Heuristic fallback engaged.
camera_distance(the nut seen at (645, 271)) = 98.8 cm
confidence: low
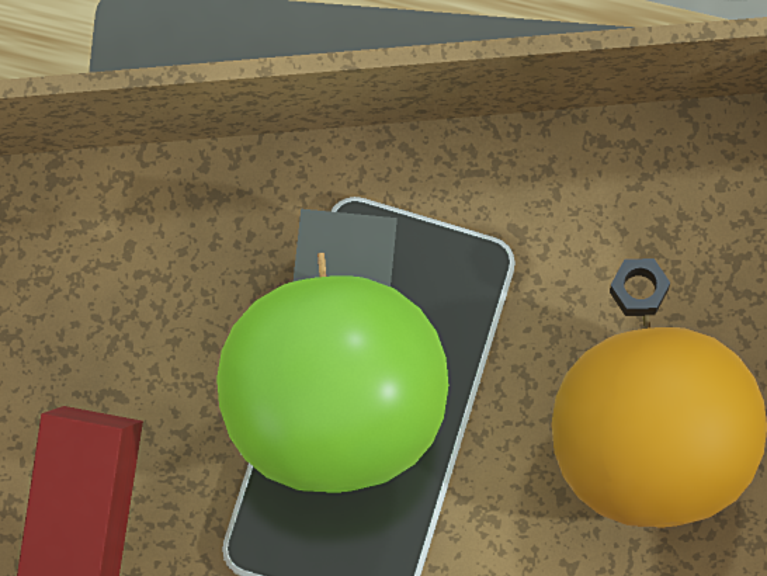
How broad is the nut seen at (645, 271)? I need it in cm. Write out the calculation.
Distance from the camera ~ 105.8 cm
Edges: (610, 287), (667, 287)
Apparent span = 667 - 610 = 57 px
Focal length ~ 2840 px
Actual span = distance from the camera * apparent span / focal length = 105.8 * 57 / 2840 = 2.1 cm
